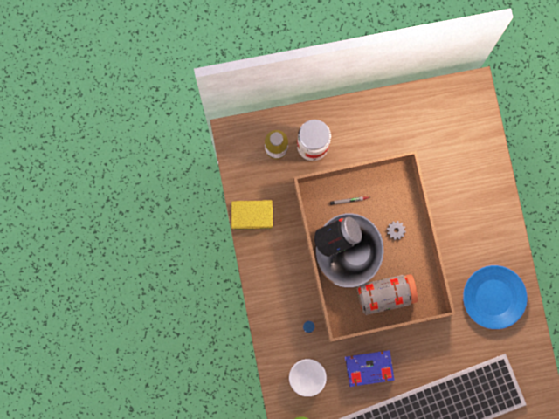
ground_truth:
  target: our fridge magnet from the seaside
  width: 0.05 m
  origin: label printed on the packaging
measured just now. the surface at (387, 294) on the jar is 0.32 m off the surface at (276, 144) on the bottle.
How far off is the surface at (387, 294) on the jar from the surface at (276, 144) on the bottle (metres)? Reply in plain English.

It comes to 0.32 m.

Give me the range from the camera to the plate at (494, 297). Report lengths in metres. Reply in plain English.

2.3 m from the camera.

